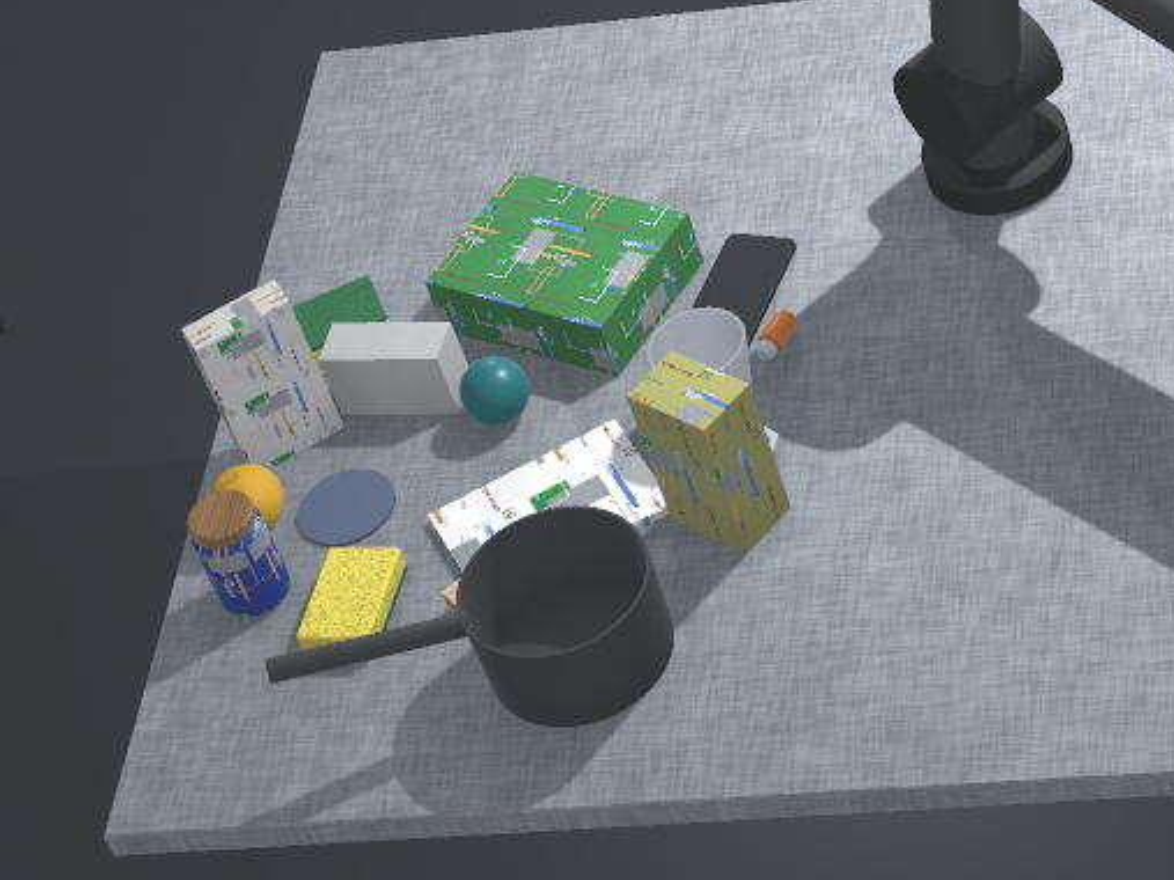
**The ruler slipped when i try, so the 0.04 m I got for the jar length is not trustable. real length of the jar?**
0.12 m end to end.

